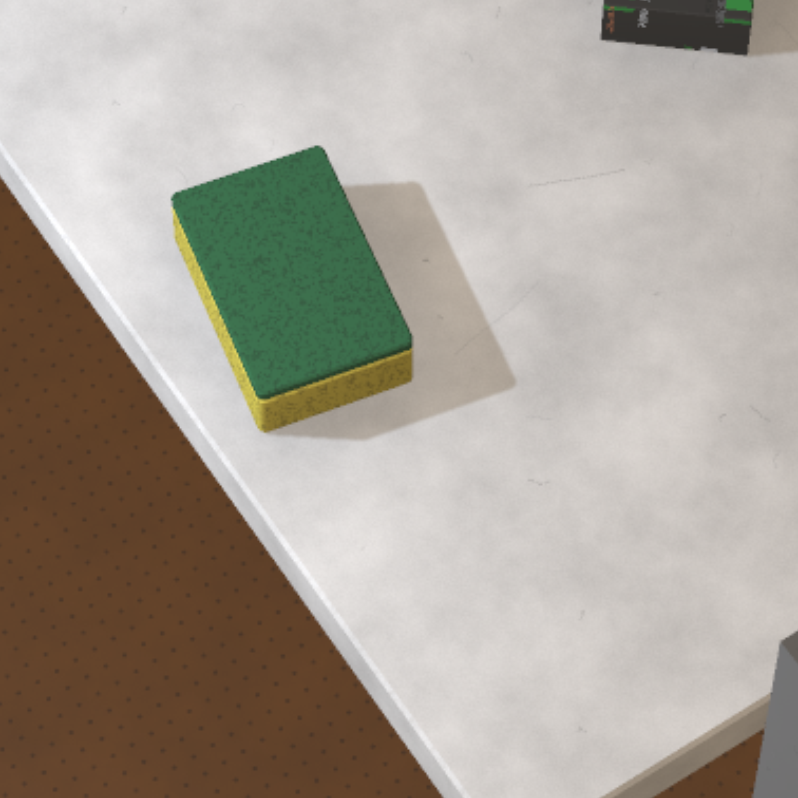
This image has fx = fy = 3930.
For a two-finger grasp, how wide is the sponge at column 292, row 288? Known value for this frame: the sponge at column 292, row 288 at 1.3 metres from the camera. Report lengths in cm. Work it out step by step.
Depth = 130.0 cm (your figure)
Endpoints: (211, 322), (372, 252)
Size in pixels = √((372 - 211)² + (322 - 252)²) = 176 px
Real size = depth × size in pixels / focal length = 130.0 × 176 / 3930 = 5.8 cm
